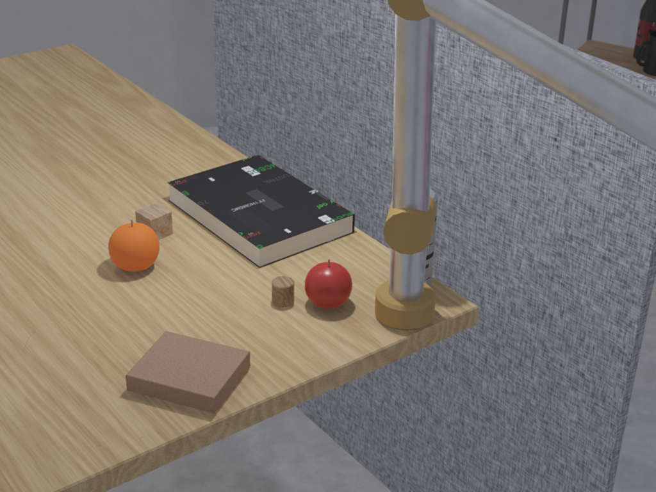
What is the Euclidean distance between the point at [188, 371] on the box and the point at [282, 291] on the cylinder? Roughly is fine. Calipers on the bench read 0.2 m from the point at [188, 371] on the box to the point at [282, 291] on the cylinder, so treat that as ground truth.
0.2 m.
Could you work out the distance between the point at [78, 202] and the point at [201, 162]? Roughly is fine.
About 0.2 m.
